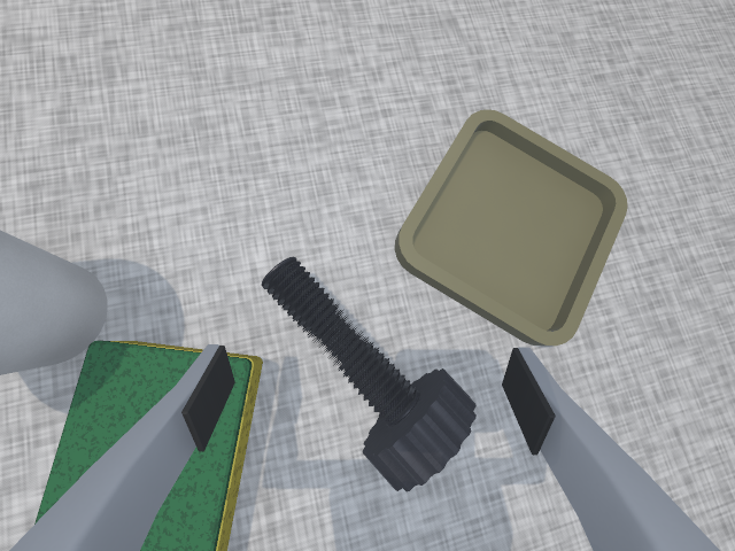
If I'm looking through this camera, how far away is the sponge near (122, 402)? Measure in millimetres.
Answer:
124
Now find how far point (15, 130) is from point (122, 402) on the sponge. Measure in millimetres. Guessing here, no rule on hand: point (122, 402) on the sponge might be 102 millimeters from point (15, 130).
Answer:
159
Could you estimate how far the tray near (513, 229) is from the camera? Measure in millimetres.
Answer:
184
